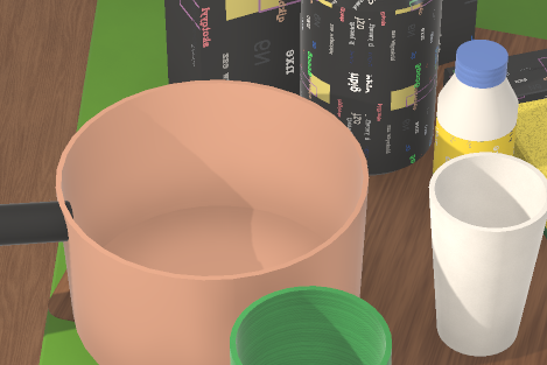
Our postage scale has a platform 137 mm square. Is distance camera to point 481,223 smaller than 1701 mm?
Yep
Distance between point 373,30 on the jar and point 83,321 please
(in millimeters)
238
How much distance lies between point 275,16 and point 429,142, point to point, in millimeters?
125
